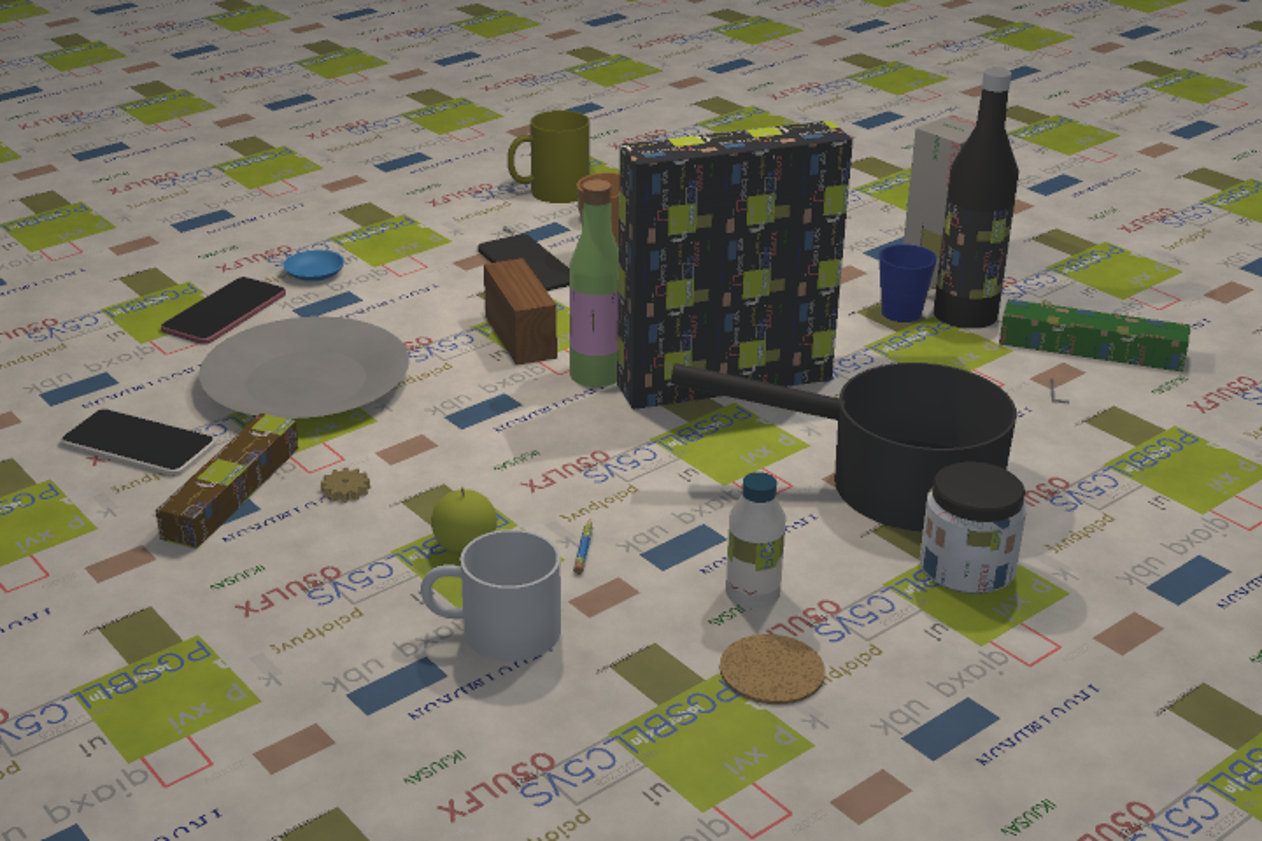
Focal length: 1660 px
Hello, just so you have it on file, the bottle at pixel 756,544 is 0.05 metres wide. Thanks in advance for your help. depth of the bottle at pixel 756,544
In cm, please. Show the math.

Real span = 5.0 cm (from the question)
Edge pixels: (728, 538), (784, 541)
Span in the image = √((784 − 728)² + (541 − 538)²) = 56 px
Distance from the camera = focal length × real span ÷ span in the image = 1660 × 5.0 ÷ 56 = 148.2 cm
